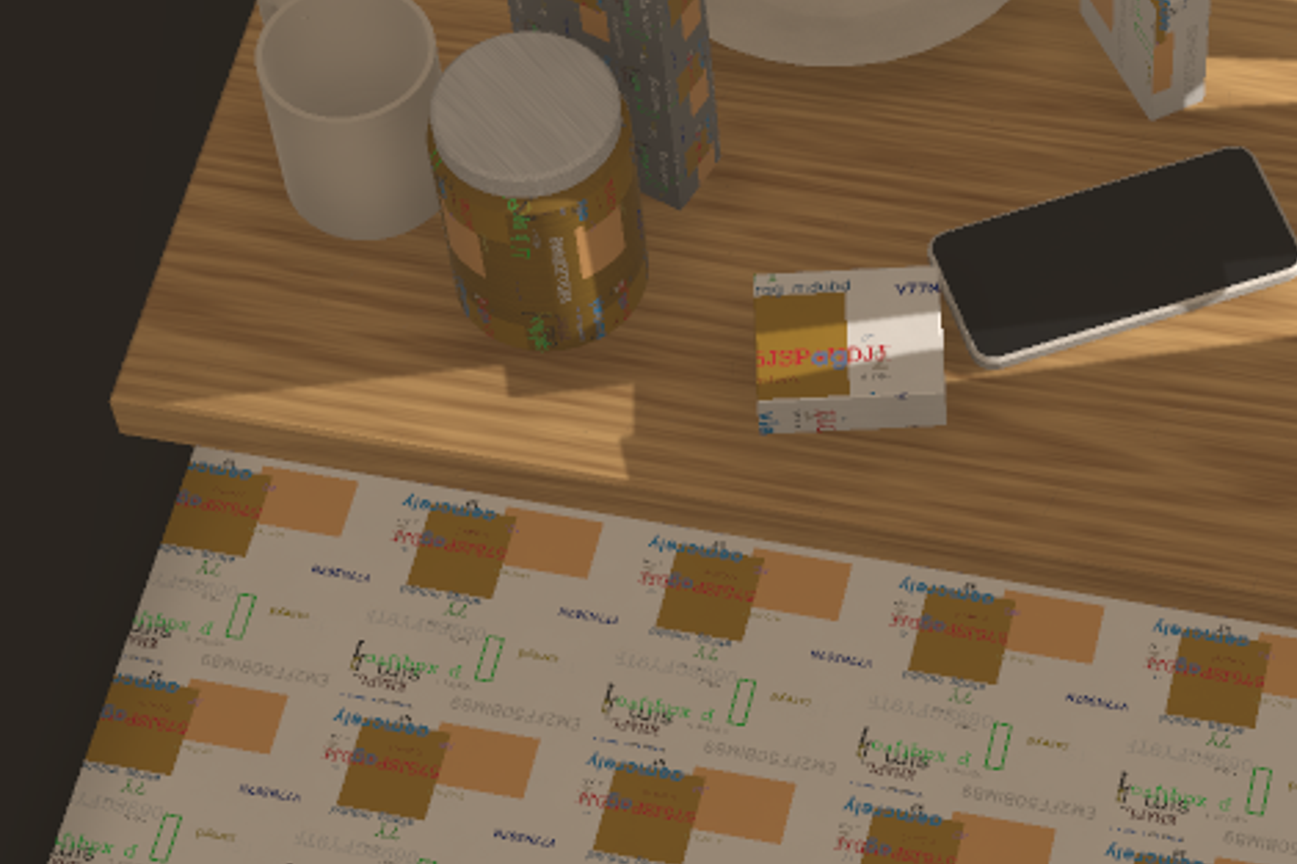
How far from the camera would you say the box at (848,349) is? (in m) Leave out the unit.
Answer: 1.79
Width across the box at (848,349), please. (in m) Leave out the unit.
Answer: 0.08
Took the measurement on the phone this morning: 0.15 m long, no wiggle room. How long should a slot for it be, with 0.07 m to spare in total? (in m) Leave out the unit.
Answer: 0.22
